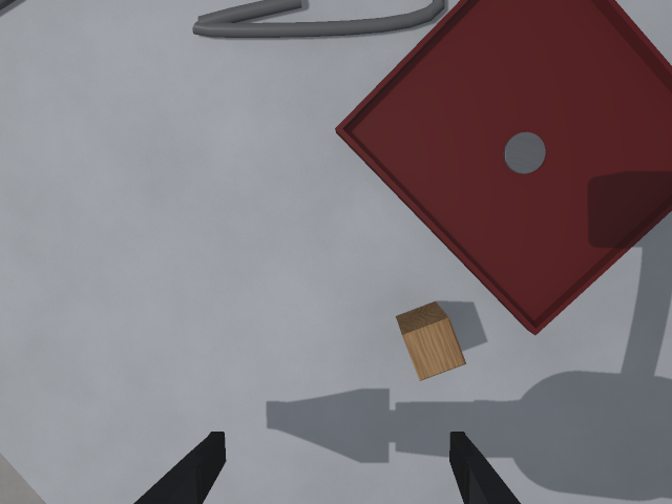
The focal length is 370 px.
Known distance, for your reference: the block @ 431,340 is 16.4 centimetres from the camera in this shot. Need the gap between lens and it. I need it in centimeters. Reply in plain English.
16.4 centimetres.
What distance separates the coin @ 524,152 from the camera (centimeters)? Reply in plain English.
The depth is 18 centimetres.
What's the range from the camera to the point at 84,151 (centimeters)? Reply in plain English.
The depth is 20.1 centimetres.
